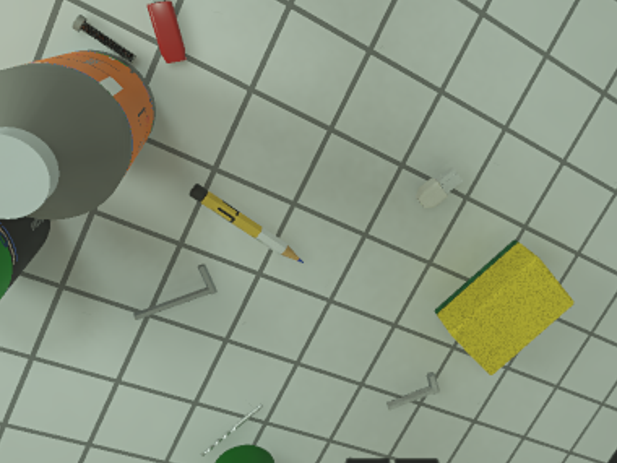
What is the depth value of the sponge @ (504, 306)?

Roughly 42.4 cm.

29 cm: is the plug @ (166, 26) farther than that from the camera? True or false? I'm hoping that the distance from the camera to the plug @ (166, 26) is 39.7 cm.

True.

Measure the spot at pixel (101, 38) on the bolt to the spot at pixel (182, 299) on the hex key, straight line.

Roughly 17.3 cm.

